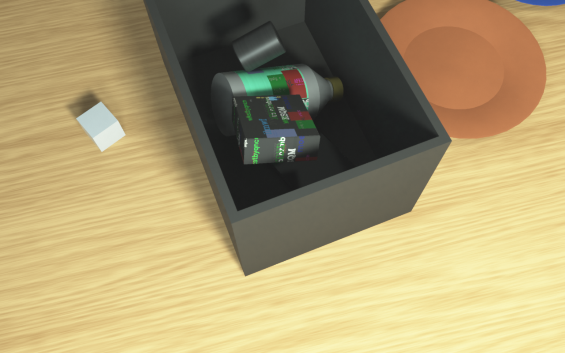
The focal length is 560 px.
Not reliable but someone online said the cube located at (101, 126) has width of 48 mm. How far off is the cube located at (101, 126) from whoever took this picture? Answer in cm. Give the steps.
True size ≈ 3.6 cm
Opposite edges: (88, 135), (114, 117)
Size in pixels = sqrt((114 - 88)^2 + (135 - 117)^2) = 32 px
Depth = focal length * true size / size in pixels = 560 * 3.6 / 32 = 63.0 cm
